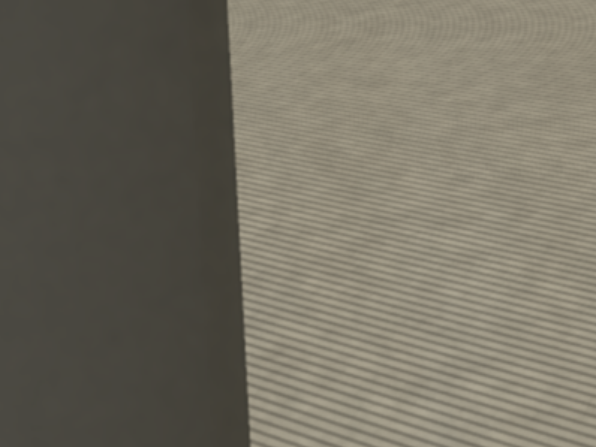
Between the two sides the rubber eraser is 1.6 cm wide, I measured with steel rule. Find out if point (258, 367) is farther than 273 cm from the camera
no
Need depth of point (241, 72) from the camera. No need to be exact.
~358 cm
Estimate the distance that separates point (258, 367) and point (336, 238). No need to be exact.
~46 cm
